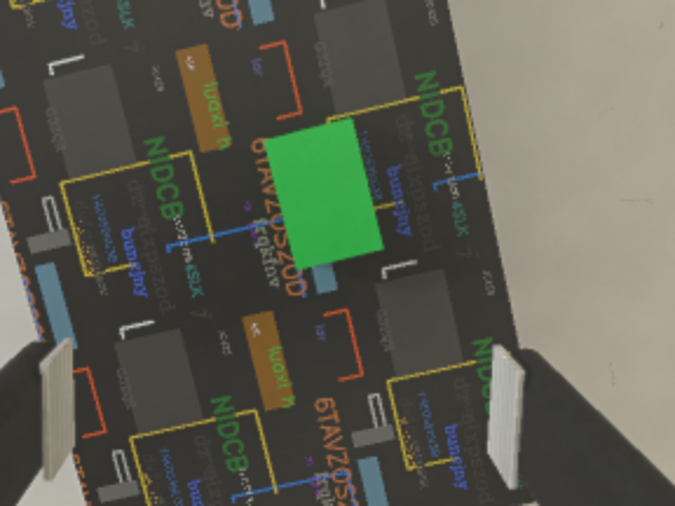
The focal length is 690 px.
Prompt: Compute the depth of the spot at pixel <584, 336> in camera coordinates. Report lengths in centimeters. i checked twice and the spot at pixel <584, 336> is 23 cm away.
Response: 23

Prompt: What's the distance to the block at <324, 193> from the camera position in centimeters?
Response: 14.7

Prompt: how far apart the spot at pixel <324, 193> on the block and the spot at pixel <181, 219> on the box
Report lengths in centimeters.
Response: 3.5

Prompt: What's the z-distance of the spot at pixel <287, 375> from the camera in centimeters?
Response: 16.7

